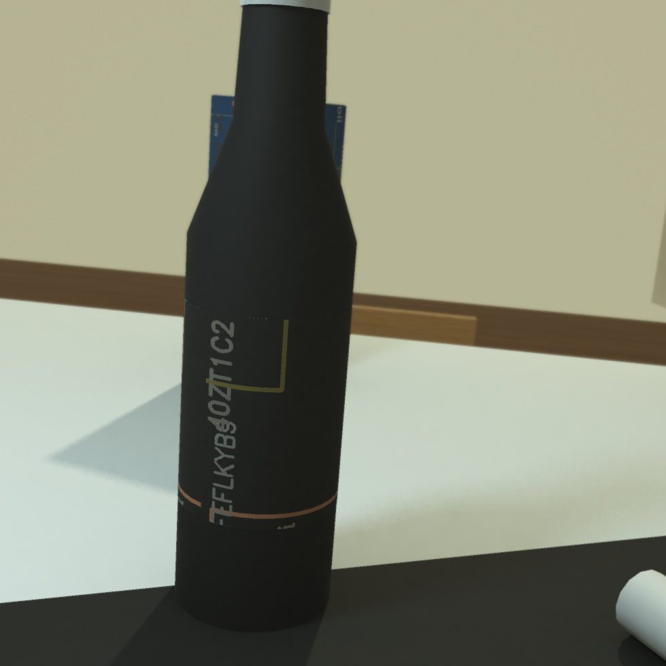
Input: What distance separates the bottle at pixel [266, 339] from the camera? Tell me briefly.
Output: I'd say 0.298 metres.
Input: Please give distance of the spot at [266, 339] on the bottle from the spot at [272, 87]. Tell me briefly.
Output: My estimate is 0.082 metres.
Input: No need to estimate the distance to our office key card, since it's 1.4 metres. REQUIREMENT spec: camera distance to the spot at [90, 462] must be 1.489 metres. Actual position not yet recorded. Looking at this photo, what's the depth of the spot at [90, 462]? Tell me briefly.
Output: Close to 0.47 metres.
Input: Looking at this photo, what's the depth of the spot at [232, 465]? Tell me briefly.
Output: Estimated at 0.309 metres.
